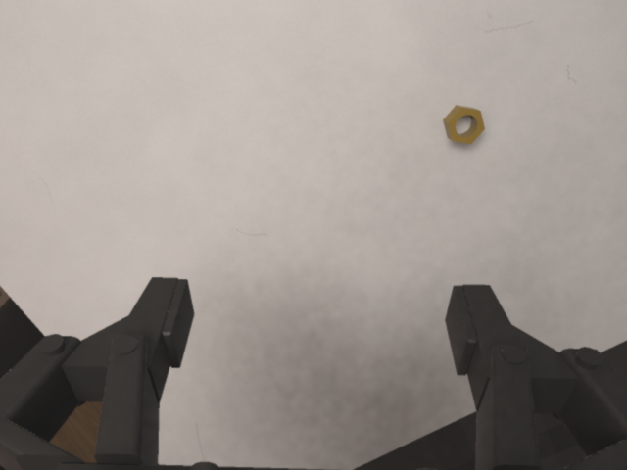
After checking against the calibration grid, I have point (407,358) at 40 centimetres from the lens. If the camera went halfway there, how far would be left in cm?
20

